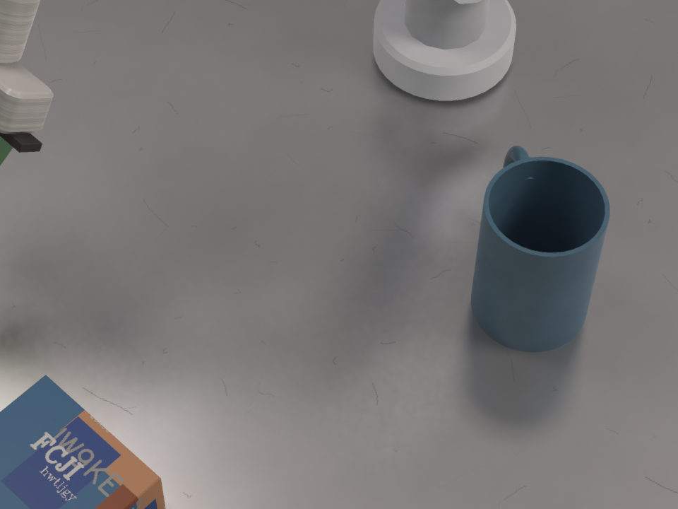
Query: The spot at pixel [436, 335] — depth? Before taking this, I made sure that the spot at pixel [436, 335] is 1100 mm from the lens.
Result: 1100 mm
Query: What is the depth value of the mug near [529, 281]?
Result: 1030 mm
